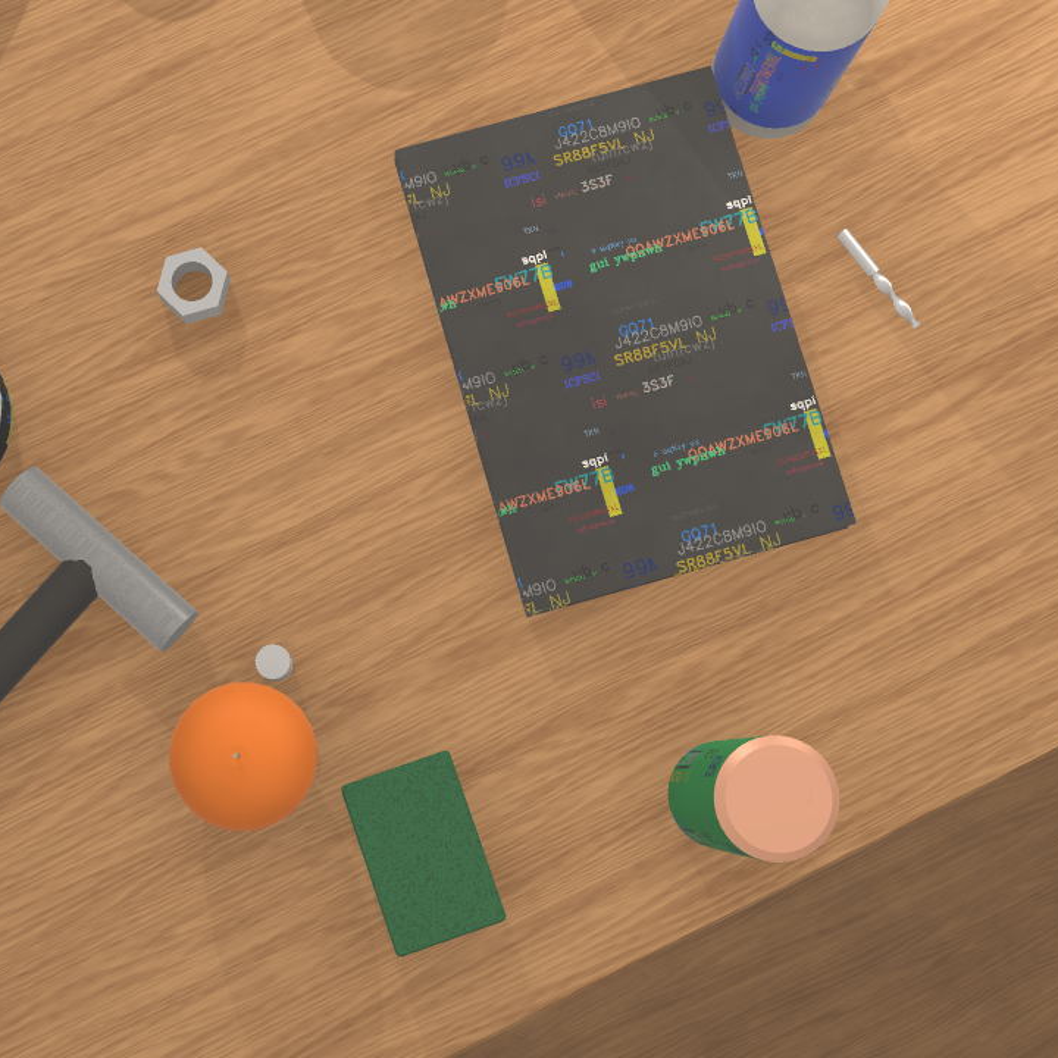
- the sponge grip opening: 2.2 inches.
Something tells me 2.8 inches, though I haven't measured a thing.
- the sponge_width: 2.2 inches.
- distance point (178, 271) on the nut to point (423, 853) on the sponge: 12.5 inches.
